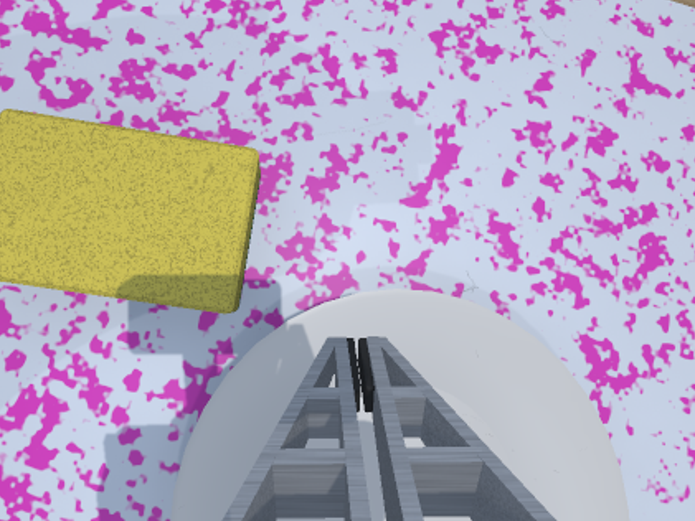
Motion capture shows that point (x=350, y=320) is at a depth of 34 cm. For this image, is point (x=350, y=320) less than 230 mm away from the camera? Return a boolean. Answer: False
